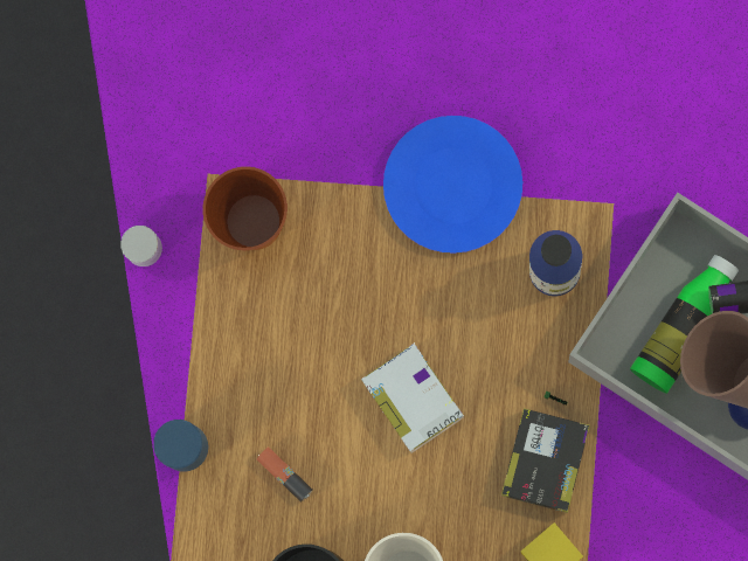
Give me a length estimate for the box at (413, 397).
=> 9 centimetres
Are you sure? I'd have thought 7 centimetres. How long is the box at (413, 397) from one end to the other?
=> 9 centimetres
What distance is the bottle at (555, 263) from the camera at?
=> 254 centimetres
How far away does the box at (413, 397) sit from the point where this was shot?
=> 265 centimetres
